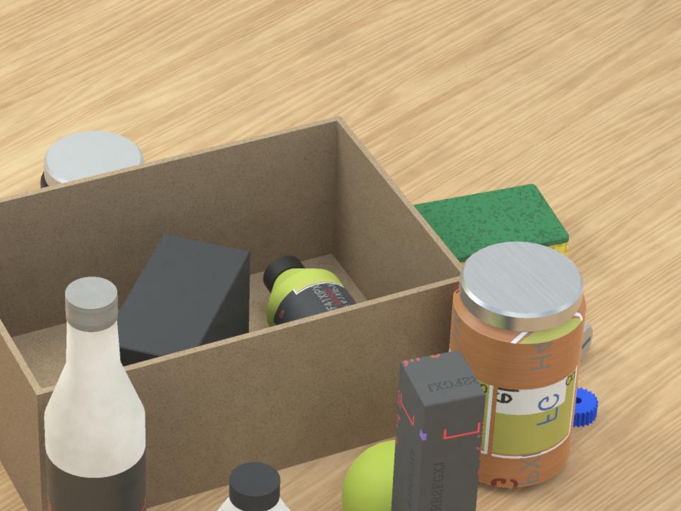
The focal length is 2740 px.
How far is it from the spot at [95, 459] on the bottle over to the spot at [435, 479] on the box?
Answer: 0.2m
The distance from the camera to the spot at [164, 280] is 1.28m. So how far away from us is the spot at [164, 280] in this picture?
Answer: 1.28m
